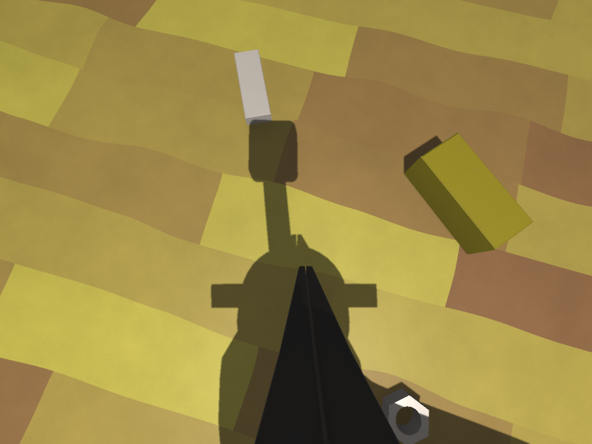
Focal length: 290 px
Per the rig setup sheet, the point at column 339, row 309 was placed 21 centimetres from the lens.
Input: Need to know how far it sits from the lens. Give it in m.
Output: 0.21
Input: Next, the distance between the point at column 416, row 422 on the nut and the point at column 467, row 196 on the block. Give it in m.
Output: 0.152
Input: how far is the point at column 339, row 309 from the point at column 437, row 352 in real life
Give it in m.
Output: 0.074
